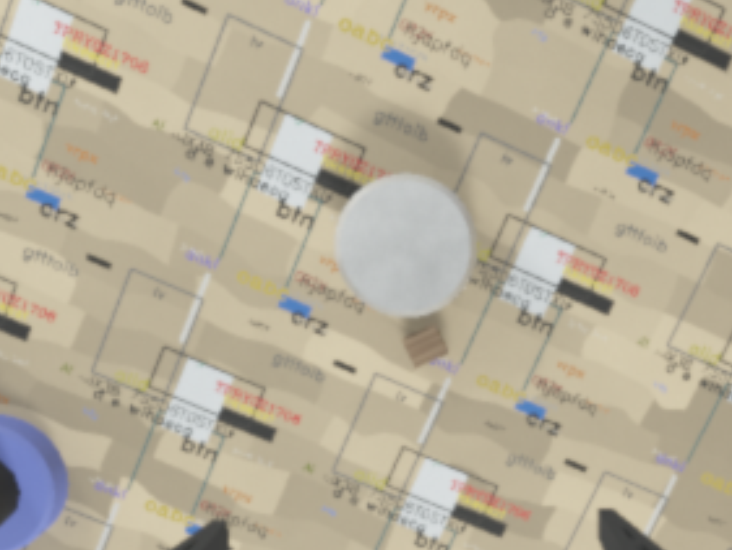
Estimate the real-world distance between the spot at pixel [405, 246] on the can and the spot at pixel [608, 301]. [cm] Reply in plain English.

A string stretched from the spot at pixel [405, 246] on the can to the spot at pixel [608, 301] would measure 13.9 cm.

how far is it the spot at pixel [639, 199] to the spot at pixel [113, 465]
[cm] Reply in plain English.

The direct distance between the spot at pixel [639, 199] and the spot at pixel [113, 465] works out to 38.6 cm.

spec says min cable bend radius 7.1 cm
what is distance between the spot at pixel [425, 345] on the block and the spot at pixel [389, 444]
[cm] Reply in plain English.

From the spot at pixel [425, 345] on the block to the spot at pixel [389, 444] it is 7.6 cm.

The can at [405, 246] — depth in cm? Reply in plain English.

The can at [405, 246] sits 42 cm from the camera.

